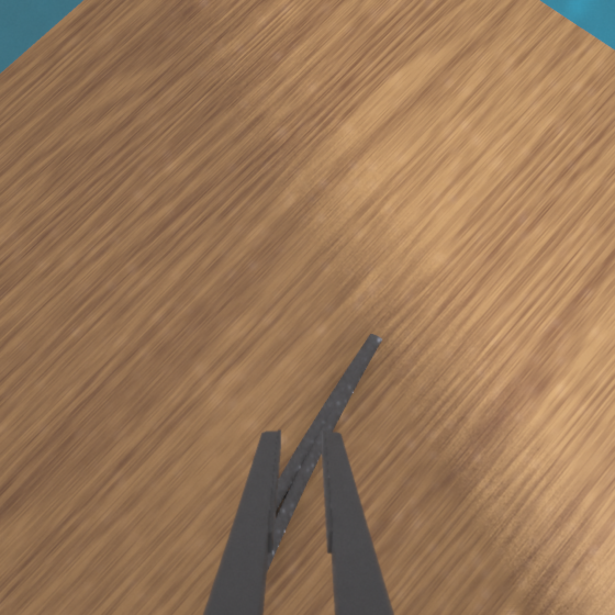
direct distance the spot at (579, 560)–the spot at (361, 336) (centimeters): 10
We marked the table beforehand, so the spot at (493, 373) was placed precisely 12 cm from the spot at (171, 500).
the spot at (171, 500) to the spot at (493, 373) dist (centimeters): 12
